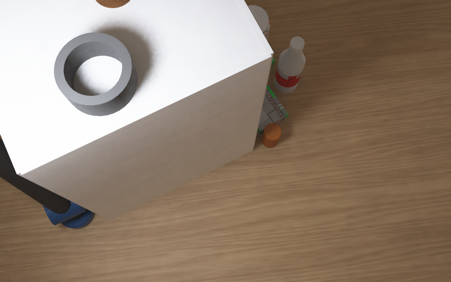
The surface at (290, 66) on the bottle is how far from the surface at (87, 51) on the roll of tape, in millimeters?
approx. 576 mm
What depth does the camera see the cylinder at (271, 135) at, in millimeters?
approx. 1245 mm
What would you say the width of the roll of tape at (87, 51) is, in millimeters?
approx. 99 mm
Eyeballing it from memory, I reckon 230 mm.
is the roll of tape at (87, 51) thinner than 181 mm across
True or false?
true
